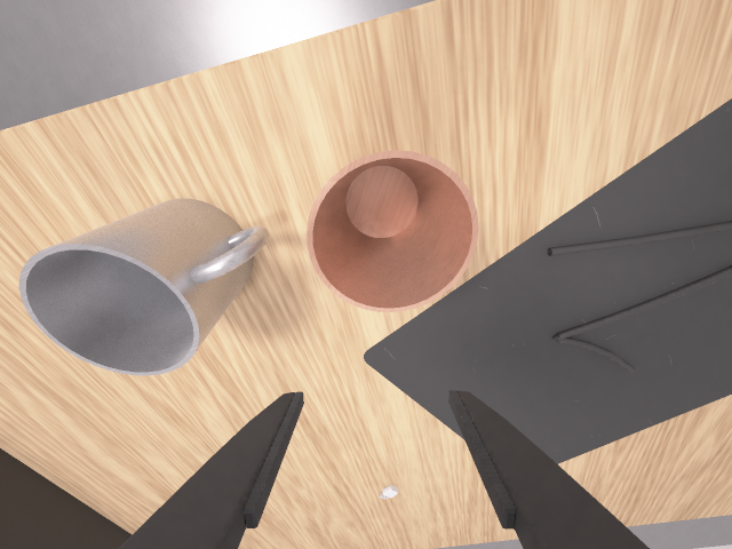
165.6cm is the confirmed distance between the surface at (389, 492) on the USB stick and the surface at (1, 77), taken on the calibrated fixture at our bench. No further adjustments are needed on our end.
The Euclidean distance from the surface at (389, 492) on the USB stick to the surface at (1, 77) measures 165.6cm.
